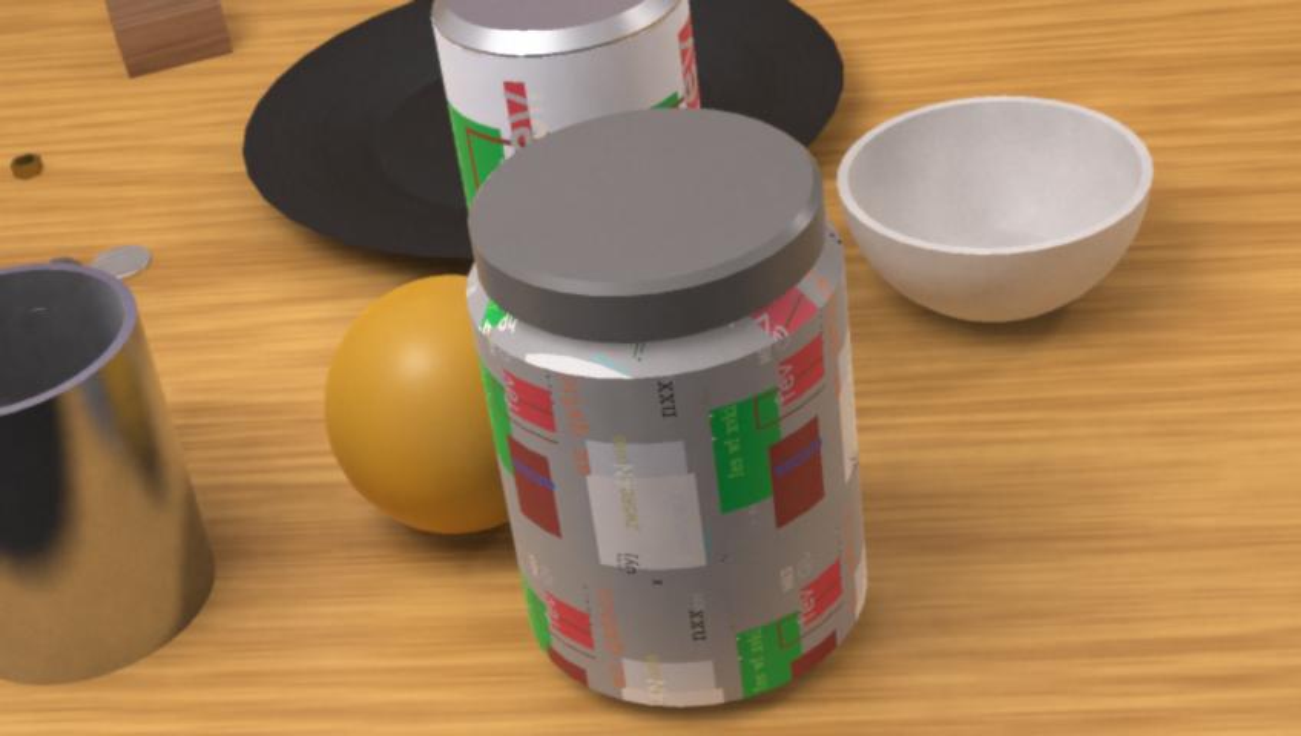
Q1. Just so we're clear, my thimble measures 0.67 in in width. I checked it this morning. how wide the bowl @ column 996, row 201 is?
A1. It measures about 3 in.

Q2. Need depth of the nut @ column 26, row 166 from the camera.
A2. About 29 in from the camera.

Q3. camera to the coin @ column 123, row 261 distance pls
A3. Depth: 27 in.

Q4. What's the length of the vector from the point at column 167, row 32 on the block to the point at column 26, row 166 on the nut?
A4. It comes to 3 in.

